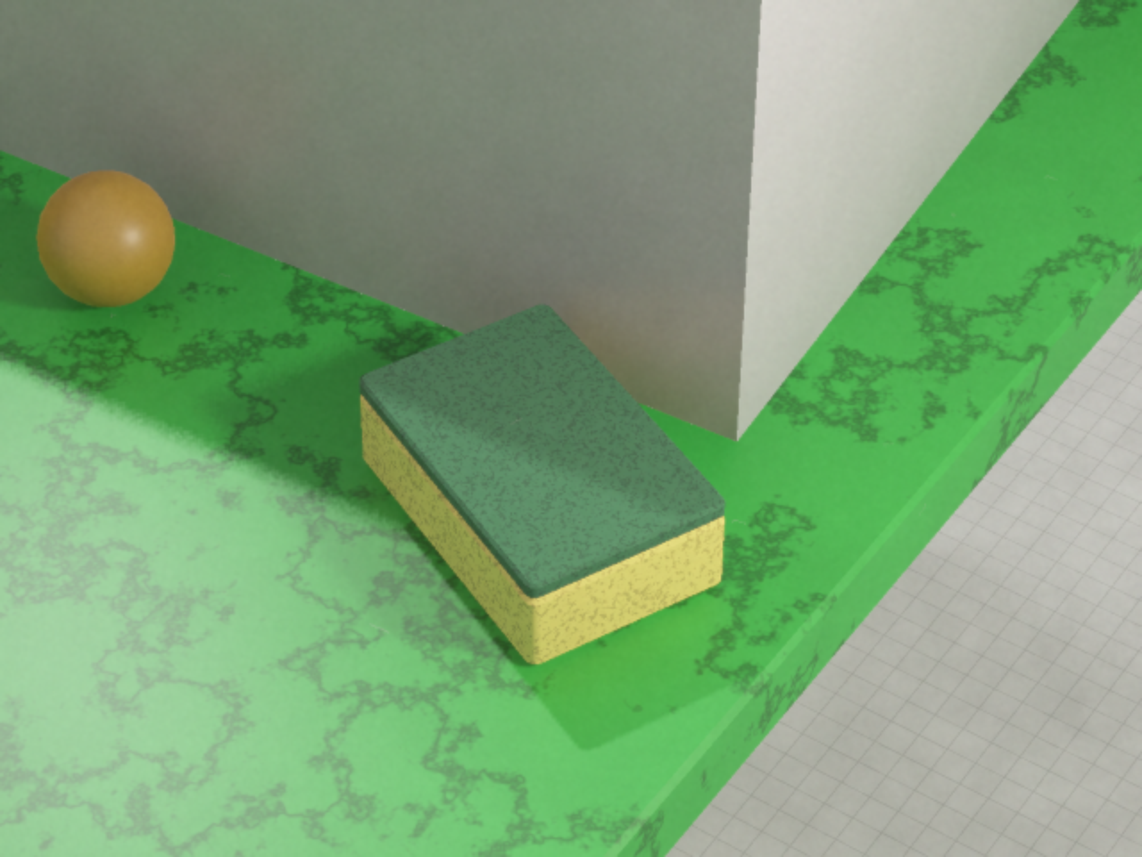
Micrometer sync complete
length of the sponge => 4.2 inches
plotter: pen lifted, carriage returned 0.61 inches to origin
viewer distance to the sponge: 36.5 inches
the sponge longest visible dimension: 4.2 inches
